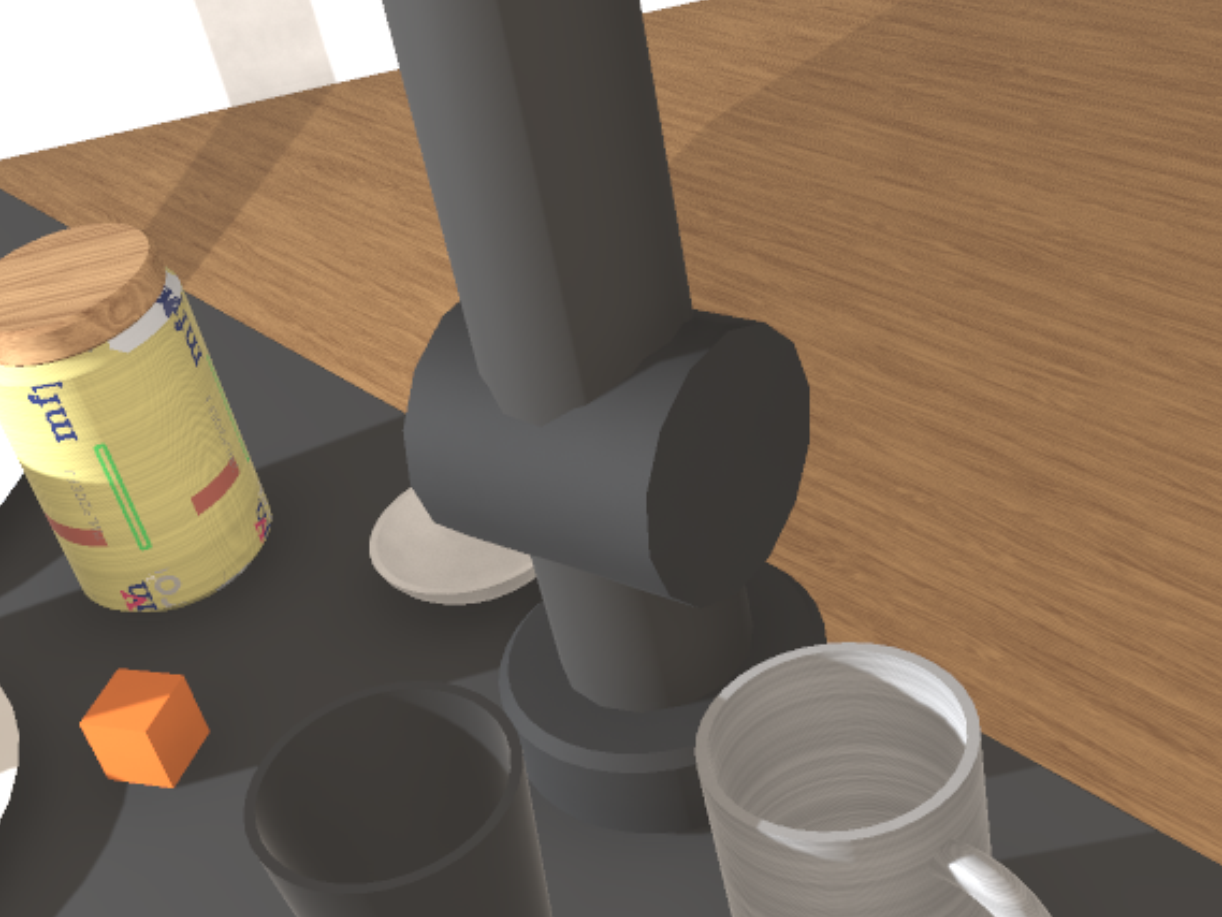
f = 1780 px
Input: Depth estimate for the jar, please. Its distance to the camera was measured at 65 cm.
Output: 65 cm
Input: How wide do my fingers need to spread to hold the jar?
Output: 8.1 cm
